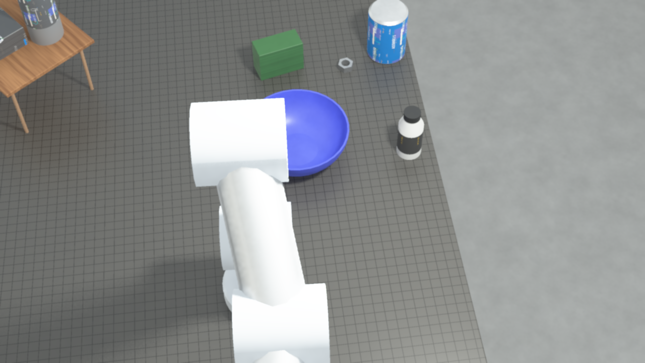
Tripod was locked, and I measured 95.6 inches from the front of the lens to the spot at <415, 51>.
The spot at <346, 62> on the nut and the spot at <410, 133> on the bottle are 9.2 inches apart.
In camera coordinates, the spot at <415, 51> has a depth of 95.6 inches.
